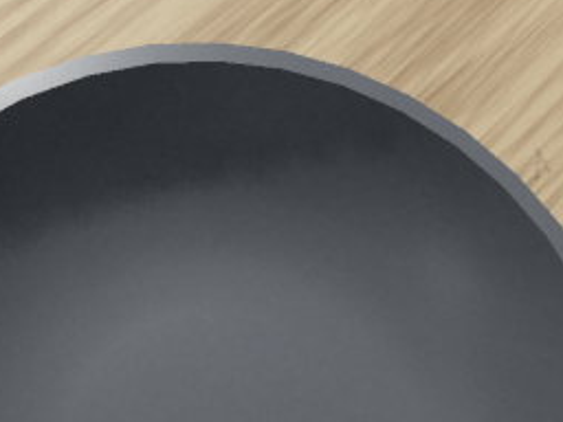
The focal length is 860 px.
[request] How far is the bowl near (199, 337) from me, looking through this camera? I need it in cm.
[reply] 12.5 centimeters
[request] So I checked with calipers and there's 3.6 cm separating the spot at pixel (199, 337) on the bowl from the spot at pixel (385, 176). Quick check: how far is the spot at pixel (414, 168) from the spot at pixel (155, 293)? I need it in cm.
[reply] 4.2 centimeters
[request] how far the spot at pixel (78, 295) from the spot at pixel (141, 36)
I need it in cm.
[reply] 4.8 centimeters
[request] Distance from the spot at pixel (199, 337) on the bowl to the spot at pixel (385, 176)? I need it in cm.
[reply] 3.6 centimeters
